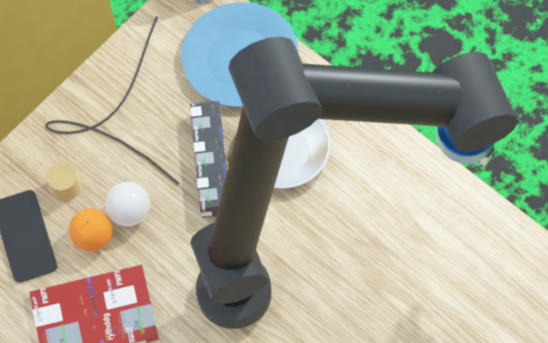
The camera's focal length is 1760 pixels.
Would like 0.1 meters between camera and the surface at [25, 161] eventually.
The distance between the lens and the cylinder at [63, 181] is 2.75 meters.
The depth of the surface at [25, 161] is 2.82 meters.
